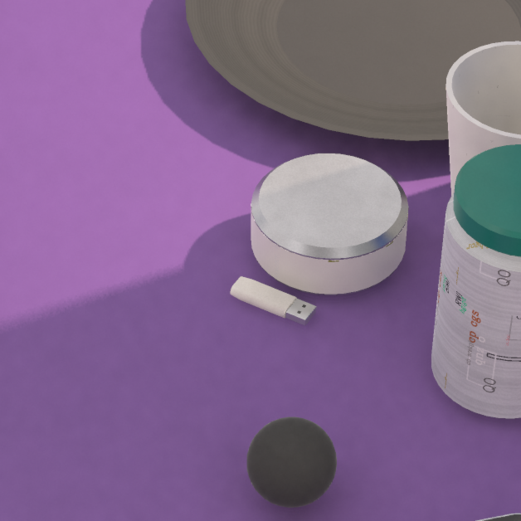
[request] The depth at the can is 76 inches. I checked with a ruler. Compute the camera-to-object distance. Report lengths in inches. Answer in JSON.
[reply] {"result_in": 76}
